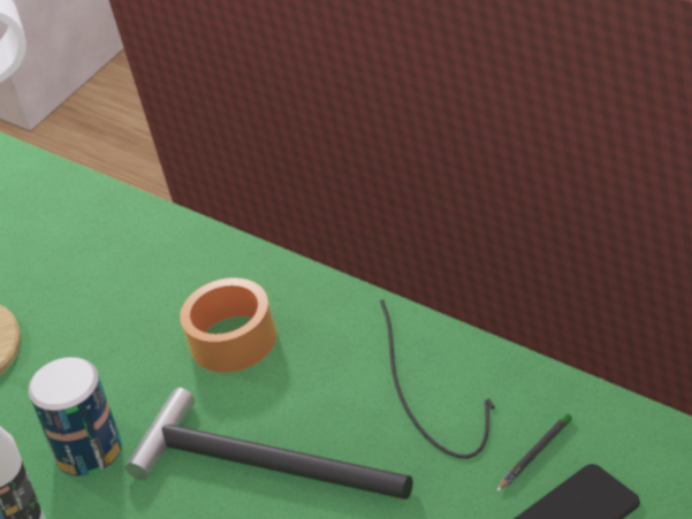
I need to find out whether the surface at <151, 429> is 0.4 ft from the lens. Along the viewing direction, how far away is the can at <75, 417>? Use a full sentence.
Relative to the camera, the can at <75, 417> sits at a depth of 9.1 ft.
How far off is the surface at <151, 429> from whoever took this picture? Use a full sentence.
Measured from the camera, the surface at <151, 429> is 9.3 ft away.
